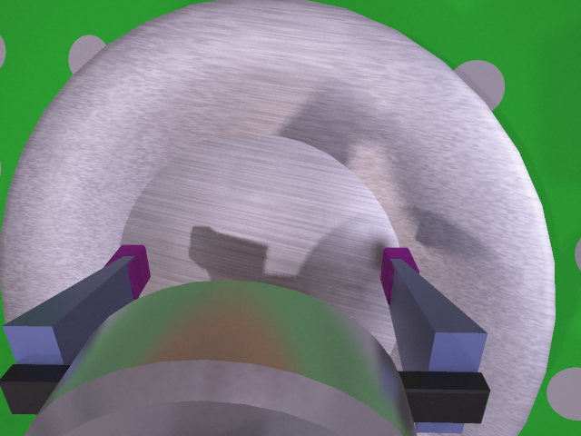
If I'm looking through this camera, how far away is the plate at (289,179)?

Around 167 mm.

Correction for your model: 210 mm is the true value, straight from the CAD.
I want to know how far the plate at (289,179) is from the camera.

210 mm.

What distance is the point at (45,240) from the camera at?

Depth: 227 mm.

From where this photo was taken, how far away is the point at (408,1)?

The depth is 196 mm.

